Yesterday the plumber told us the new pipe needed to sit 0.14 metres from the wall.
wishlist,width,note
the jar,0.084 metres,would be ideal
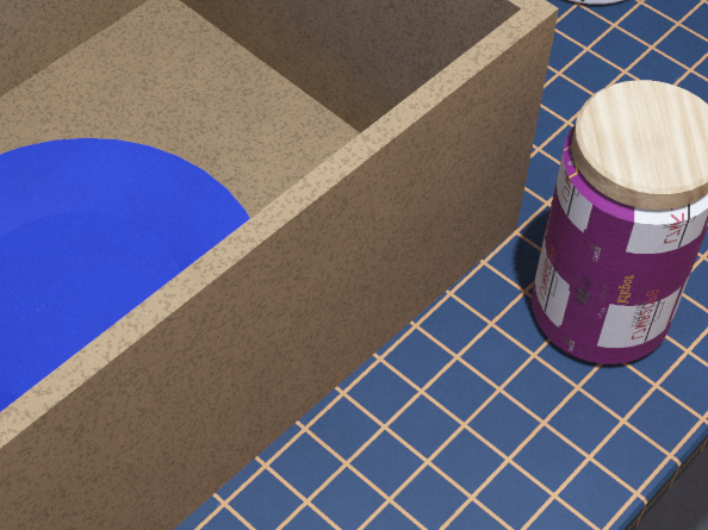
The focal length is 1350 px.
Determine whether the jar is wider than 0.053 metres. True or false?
true
